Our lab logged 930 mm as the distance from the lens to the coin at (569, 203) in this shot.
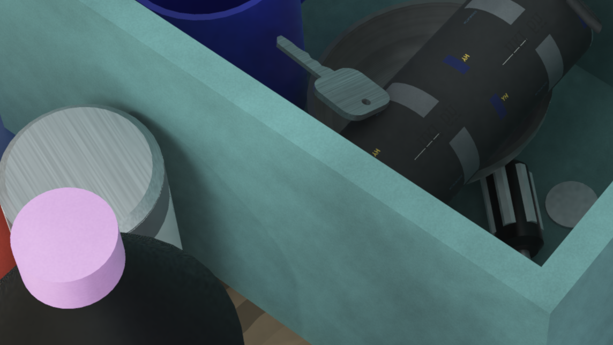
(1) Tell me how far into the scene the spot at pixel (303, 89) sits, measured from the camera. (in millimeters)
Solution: Roughly 952 mm
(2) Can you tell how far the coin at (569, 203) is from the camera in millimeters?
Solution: 930 mm
